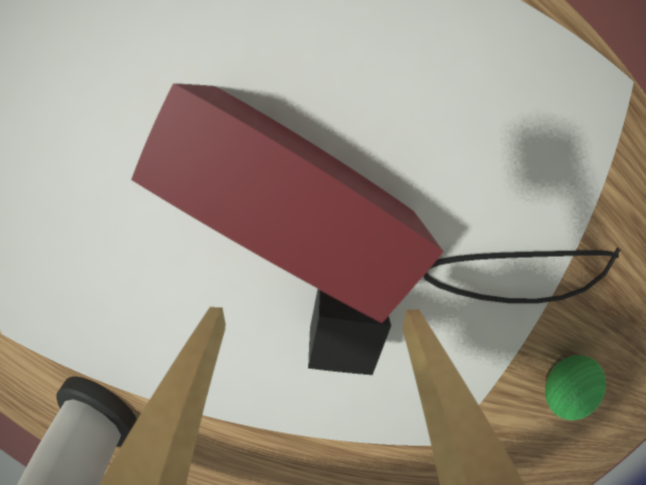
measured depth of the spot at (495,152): 16.2 centimetres
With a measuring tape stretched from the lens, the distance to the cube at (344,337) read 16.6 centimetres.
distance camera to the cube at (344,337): 16.6 centimetres
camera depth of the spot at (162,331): 21.3 centimetres
